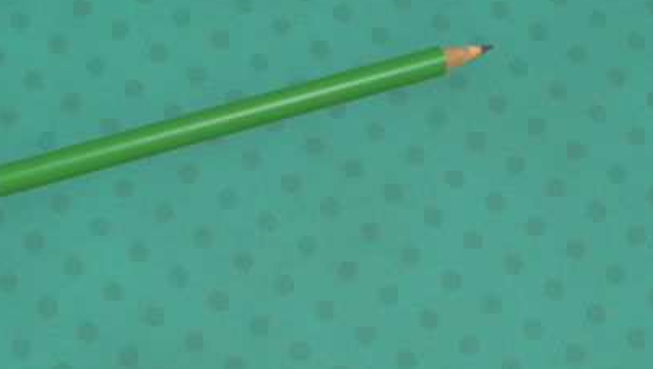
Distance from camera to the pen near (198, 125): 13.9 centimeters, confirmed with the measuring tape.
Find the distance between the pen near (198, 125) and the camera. 13.9 centimeters
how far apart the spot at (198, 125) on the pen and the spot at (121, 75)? Approximately 1.9 centimeters
